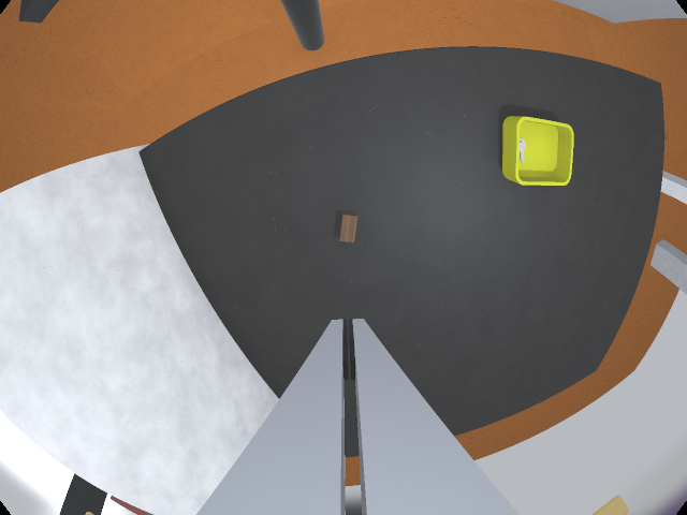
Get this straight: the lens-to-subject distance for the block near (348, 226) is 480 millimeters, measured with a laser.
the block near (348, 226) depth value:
480 millimeters
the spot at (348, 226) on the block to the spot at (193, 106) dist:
1168 millimeters
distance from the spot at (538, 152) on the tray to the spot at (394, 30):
972 millimeters
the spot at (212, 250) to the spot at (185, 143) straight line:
233 millimeters
